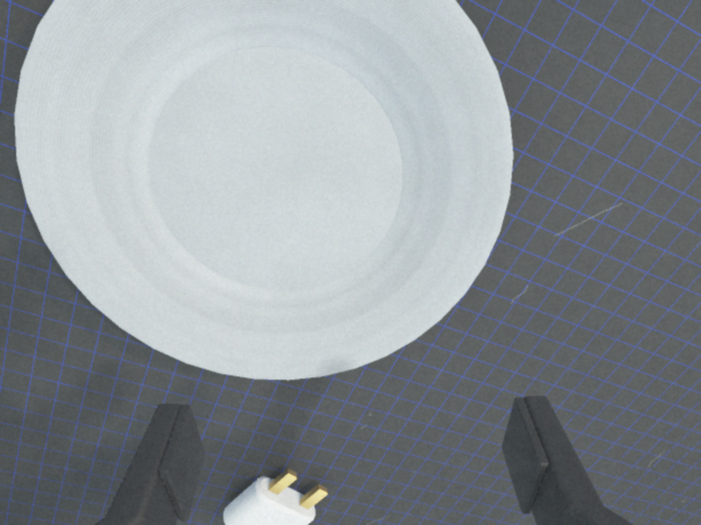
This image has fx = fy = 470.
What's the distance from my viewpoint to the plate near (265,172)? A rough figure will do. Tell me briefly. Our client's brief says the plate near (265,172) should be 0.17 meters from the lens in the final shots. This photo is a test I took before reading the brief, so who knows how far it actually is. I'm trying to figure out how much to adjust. About 0.18 meters.
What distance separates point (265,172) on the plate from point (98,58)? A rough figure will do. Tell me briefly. Roughly 0.06 meters.
